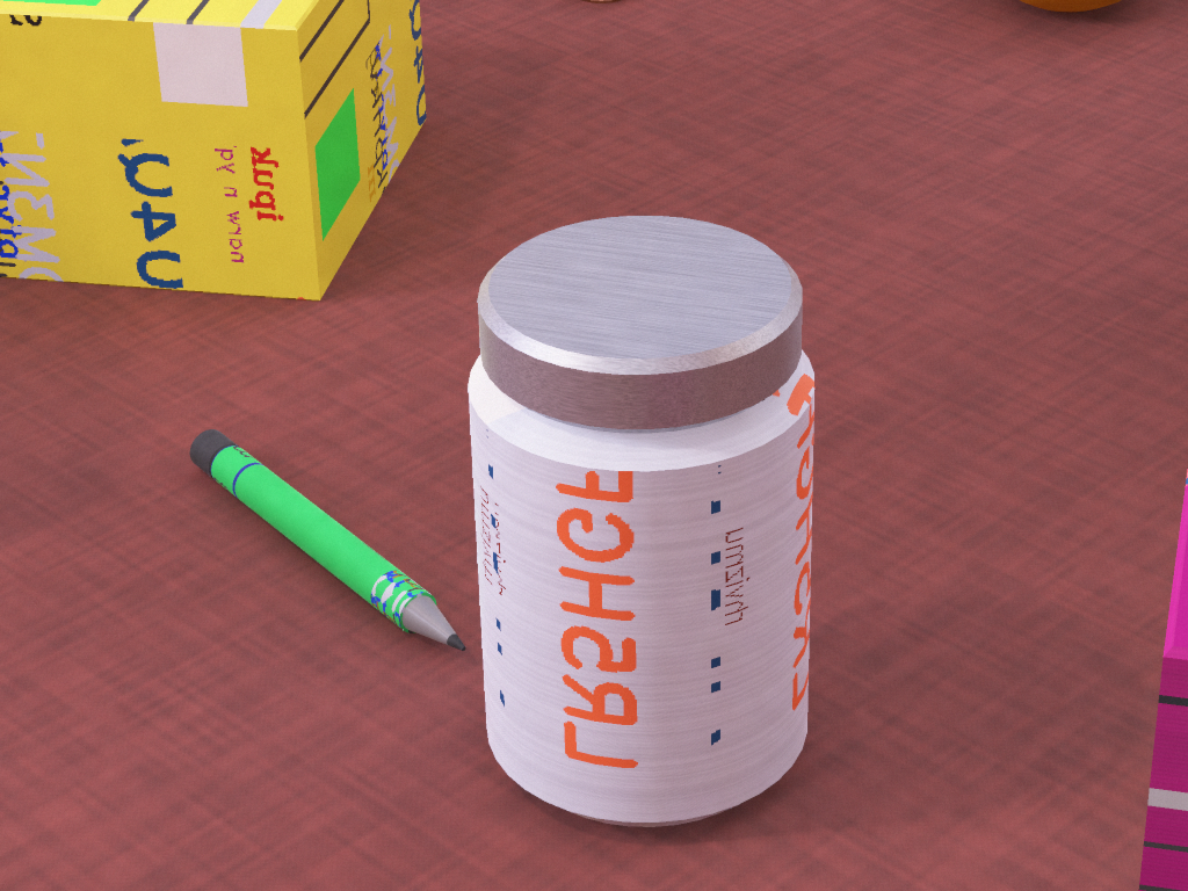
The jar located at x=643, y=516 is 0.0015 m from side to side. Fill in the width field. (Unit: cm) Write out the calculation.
0.0015 m can't be right, so I'll go by the picture.
Depth ≈ 51.0 cm
Endpoints: (476, 521), (811, 521)
Size in pixels = 811 − 476 = 335 px
Focal length ≈ 2750 px
Real size = depth × size in pixels ÷ focal length = 51.0 × 335 ÷ 2750 = 6.2 cm
